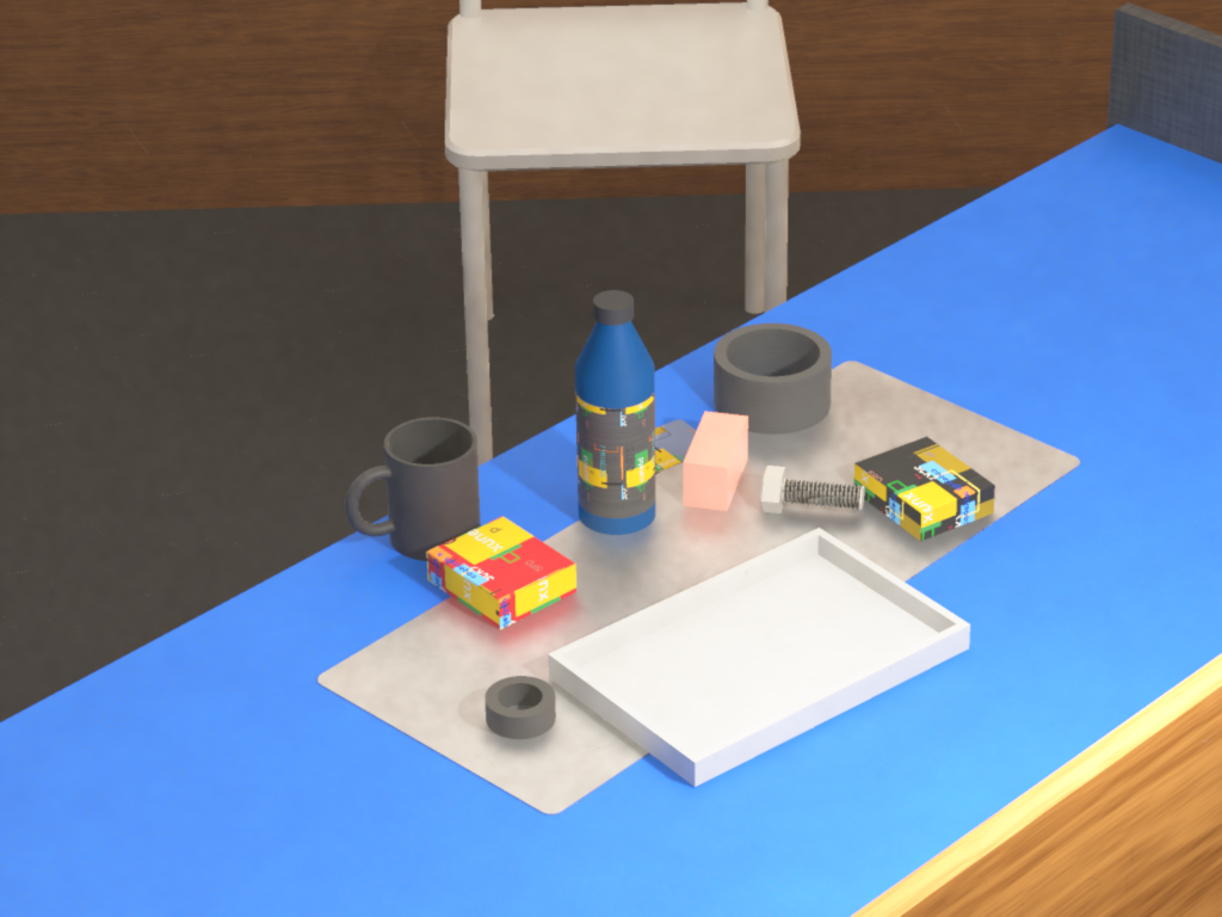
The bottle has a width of 6 cm.
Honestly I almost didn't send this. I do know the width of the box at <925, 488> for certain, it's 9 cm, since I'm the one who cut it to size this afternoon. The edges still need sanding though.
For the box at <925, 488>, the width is 9 cm.
